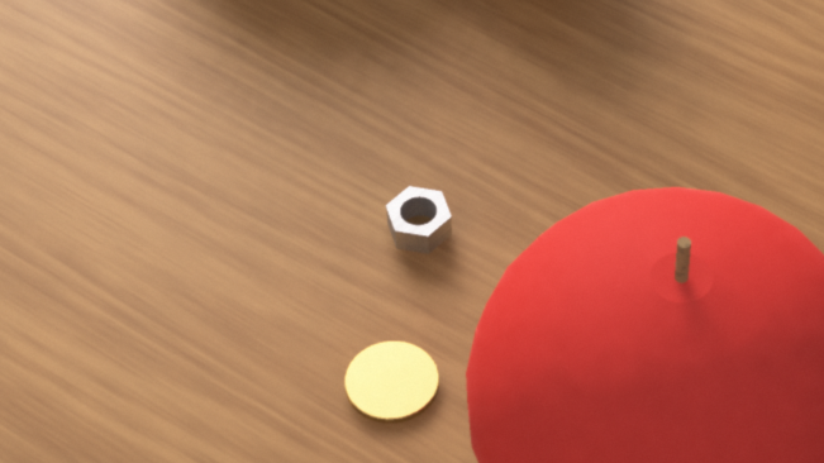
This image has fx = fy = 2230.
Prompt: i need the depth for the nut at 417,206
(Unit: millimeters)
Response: The nut at 417,206 sits about 499 mm away.

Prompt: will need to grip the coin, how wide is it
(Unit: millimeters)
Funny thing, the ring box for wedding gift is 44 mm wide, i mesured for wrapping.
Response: Around 20 mm across.

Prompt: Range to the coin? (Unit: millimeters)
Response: It's 469 mm away.

